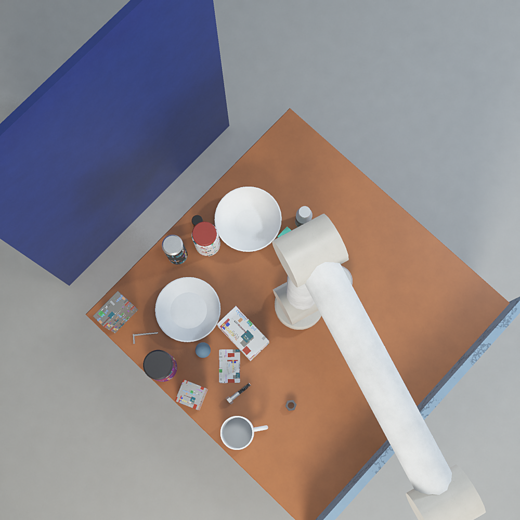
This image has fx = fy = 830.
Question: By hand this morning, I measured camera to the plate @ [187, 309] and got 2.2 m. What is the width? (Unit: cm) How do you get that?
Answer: Distance from the camera ≈ 220.0 cm (given)
Endpoints: (164, 332), (210, 286)
Apparent size = √((210 - 164)² + (332 - 286)²) = 65 px
Actual size = distance from the camera · apparent size / focal length = 220.0 · 65 / 830 = 17.2 cm
